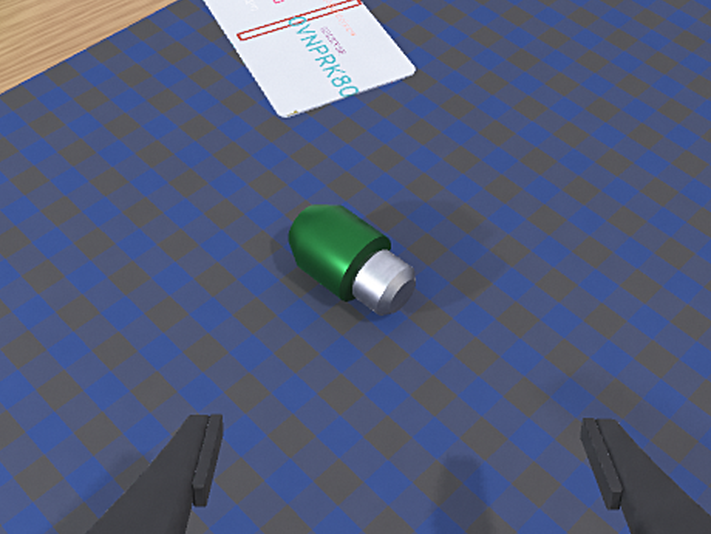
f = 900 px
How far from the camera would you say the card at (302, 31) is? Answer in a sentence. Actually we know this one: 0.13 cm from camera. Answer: Roughly 33.8 cm. The 0.13 cm figure must have the wrong number or unit.
